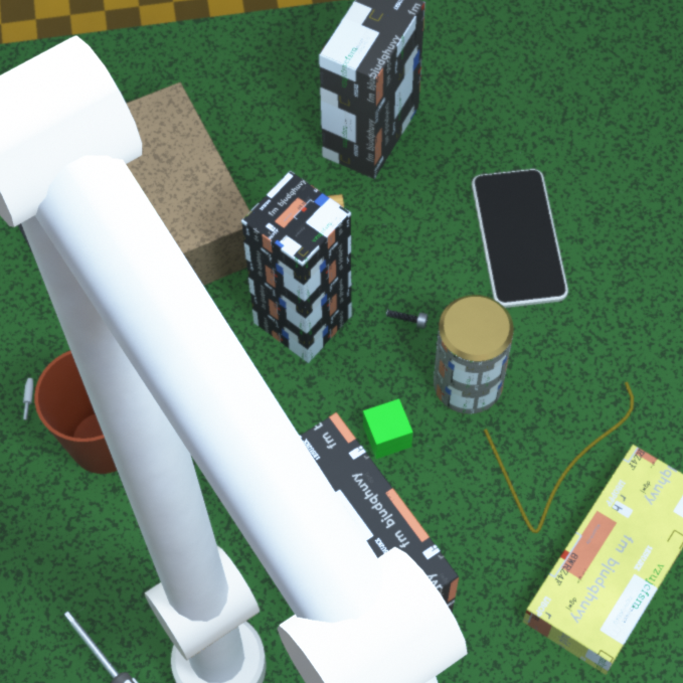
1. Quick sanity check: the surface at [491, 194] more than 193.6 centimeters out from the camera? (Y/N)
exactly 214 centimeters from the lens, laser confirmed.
Y
